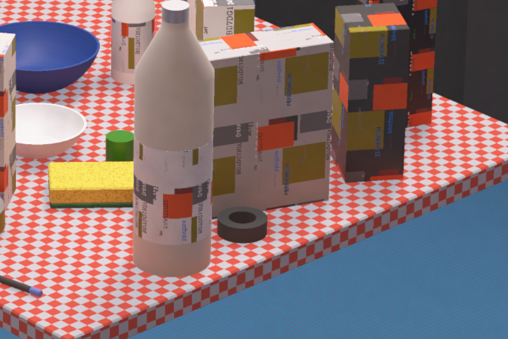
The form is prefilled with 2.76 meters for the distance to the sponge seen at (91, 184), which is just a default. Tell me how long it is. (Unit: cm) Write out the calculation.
Depth ≈ 424.3 cm
Edges: (48, 184), (133, 184)
Size in pixels = 133 - 48 = 85 px
Focal length ≈ 3660 px
Actual size = depth · size in pixels / focal length = 424.3 · 85 / 3660 = 9.9 cm
